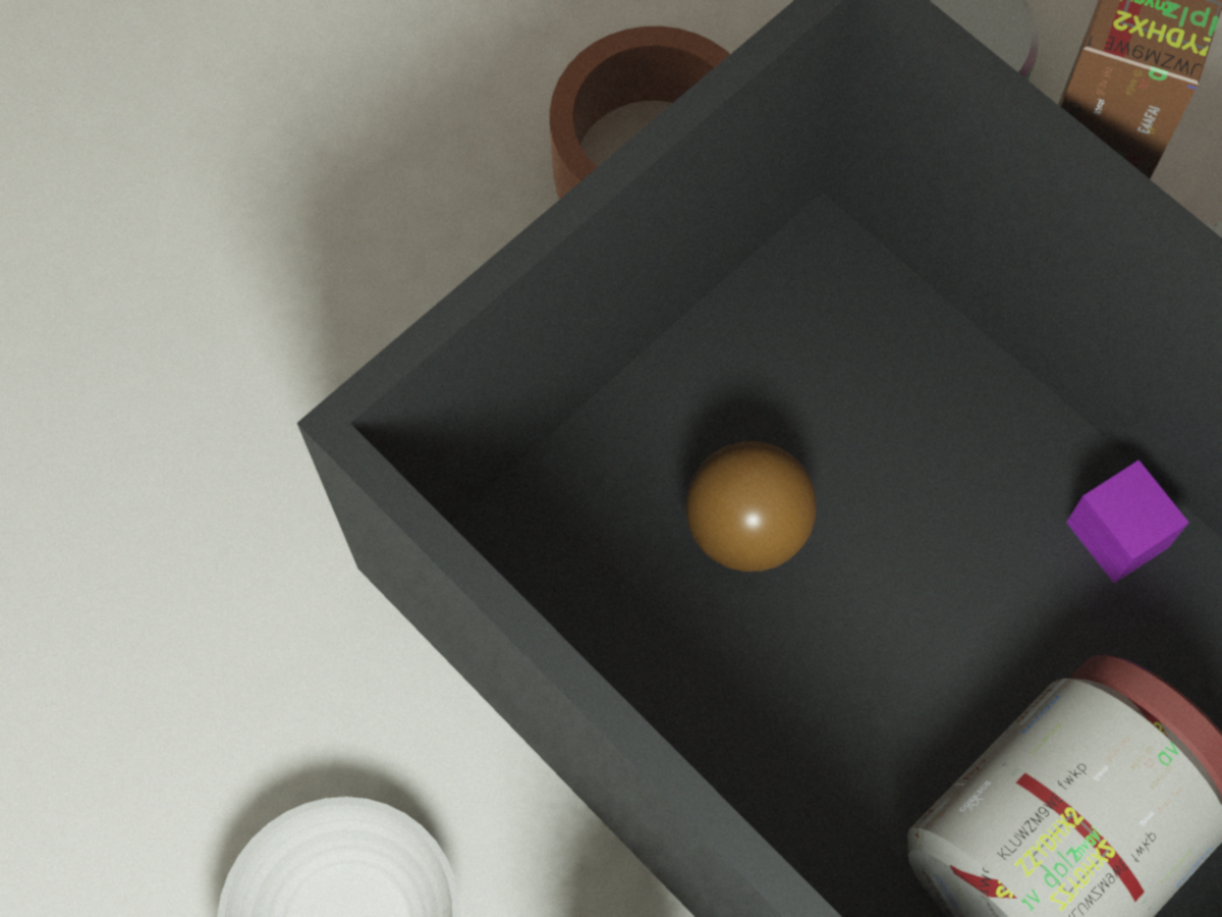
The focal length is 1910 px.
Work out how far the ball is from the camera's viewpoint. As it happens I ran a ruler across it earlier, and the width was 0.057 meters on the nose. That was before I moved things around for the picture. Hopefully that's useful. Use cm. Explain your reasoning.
Real size ≈ 5.7 cm (as stated)
Edge pixels: (685, 506), (816, 506)
Size in pixels = 816 - 685 = 131 px
Depth = focal length * real size / size in pixels = 1910 * 5.7 / 131 = 83.1 cm
